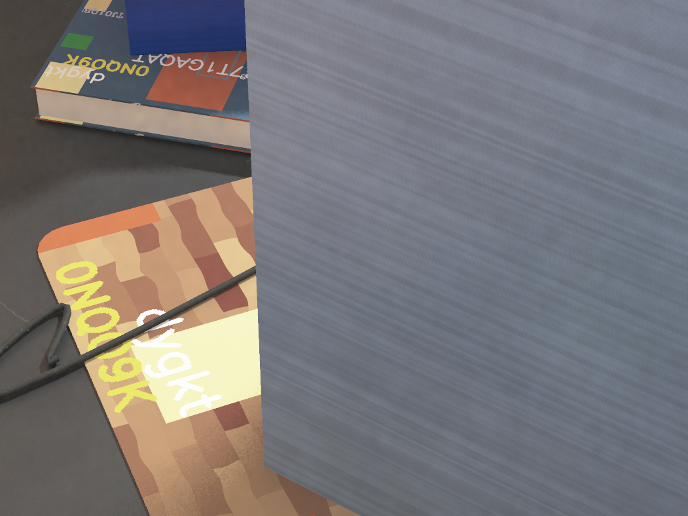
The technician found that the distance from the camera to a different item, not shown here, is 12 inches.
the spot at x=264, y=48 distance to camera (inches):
20
